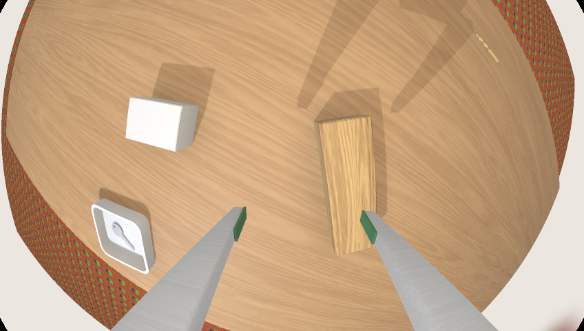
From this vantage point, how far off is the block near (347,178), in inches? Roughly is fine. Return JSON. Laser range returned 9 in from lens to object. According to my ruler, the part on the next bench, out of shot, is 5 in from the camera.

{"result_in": 9}

